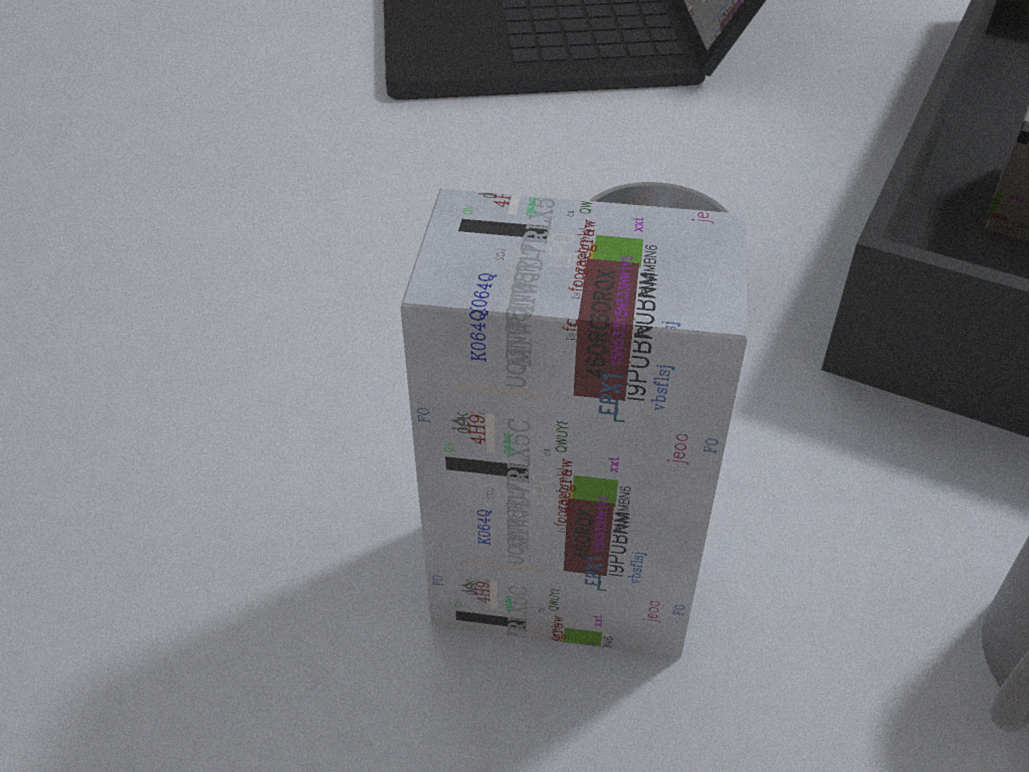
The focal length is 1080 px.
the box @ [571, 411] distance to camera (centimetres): 31.7
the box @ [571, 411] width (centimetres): 9.5
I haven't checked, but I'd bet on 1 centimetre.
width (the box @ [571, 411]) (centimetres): 9.5
